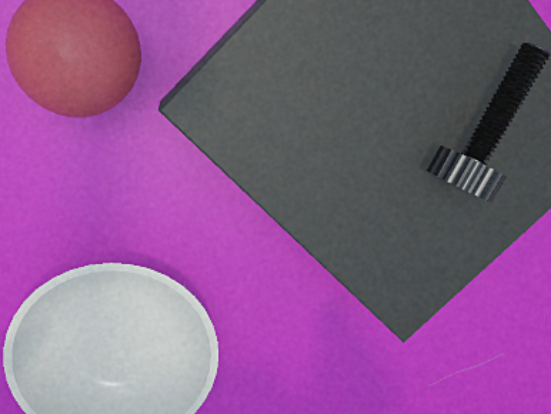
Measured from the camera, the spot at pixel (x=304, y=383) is 0.259 meters away.
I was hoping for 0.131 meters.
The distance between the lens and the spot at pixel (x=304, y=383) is 0.259 meters.
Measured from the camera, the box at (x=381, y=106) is 0.195 meters away.
